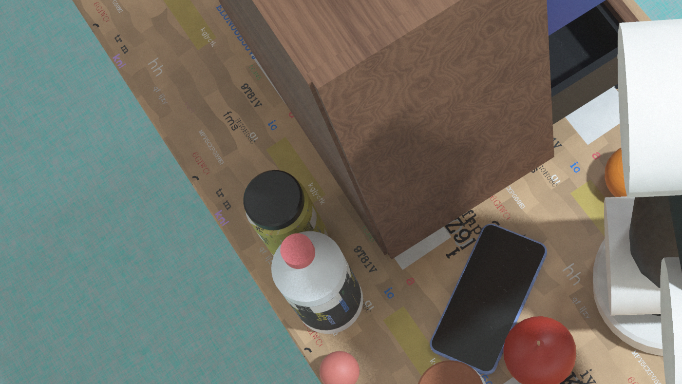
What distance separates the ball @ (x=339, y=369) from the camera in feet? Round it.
I'd estimate 4 feet.
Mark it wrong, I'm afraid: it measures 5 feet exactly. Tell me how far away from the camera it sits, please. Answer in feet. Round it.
The depth is 5 feet.
